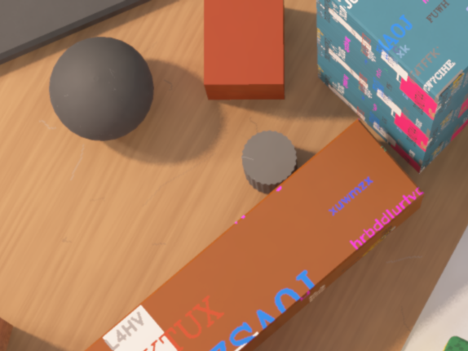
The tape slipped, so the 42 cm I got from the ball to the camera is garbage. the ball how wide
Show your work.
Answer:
Depth ≈ 91.7 cm
Edges: (59, 117), (144, 60)
Size in the image = √((144 − 59)² + (117 − 60)²) = 102 px
Focal length ≈ 2260 px
True size = depth × size in the image / focal length = 91.7 × 102 / 2260 = 4.1 cm
